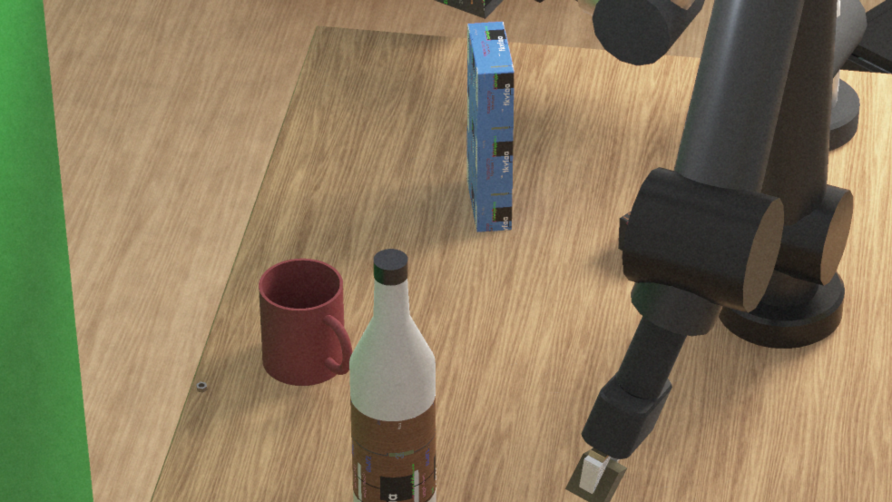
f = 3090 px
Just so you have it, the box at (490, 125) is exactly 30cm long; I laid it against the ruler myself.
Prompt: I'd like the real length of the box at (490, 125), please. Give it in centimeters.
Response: The true length of the box at (490, 125), not its pixel size, is 30cm.

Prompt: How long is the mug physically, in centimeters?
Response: The overall length of the mug works out to 17cm.

